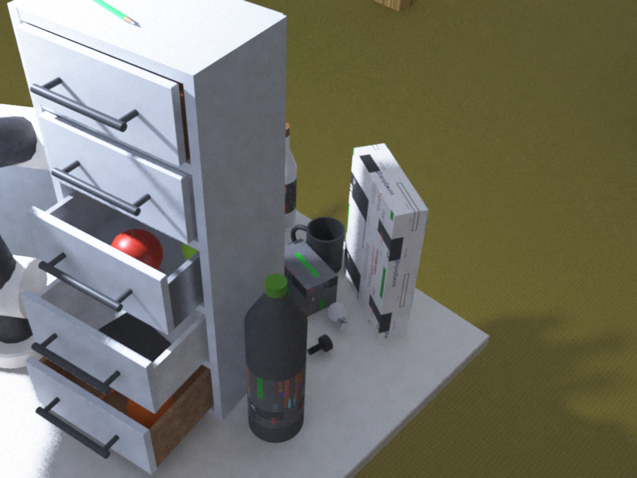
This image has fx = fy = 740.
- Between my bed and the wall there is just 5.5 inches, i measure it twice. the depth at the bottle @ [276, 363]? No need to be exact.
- It's about 40 inches away.
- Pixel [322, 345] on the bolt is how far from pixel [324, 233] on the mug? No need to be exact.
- Around 10 inches.
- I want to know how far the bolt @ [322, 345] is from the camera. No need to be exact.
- 50 inches or so.
